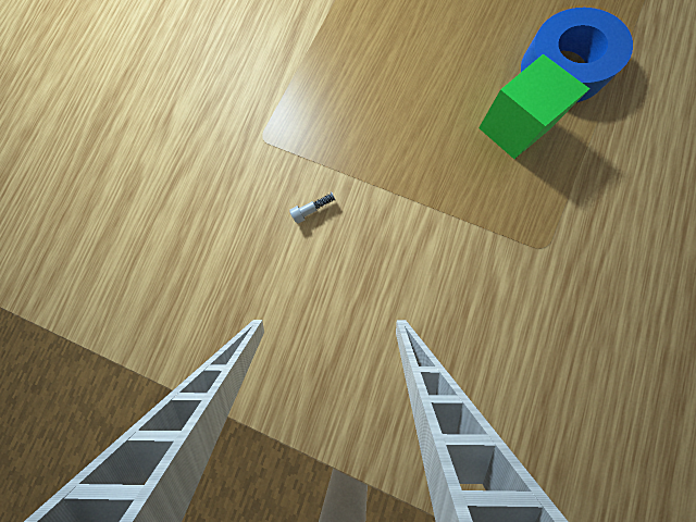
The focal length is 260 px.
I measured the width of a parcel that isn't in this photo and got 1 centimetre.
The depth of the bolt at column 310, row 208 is 20 centimetres.
